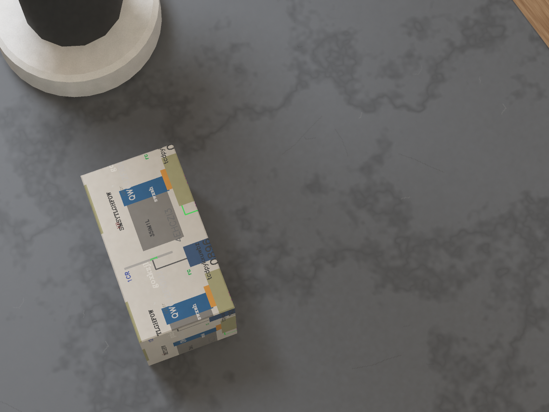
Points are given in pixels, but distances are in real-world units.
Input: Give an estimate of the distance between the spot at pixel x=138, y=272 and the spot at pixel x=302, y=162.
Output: 17 centimeters
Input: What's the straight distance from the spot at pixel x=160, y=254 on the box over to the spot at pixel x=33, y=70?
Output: 18.5 centimeters
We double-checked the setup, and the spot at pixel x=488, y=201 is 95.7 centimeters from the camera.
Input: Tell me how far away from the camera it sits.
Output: 95.7 centimeters
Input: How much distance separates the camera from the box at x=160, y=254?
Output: 86.5 centimeters
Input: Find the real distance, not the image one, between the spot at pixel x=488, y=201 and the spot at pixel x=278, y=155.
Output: 15.7 centimeters
